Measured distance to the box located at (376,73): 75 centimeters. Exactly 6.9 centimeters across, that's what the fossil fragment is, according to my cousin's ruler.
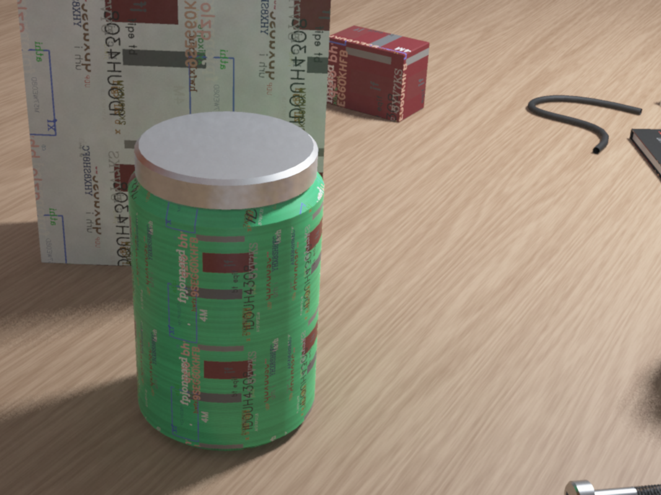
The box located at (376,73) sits 75 centimeters from the camera.
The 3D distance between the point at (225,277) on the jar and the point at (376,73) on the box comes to 39.1 centimeters.
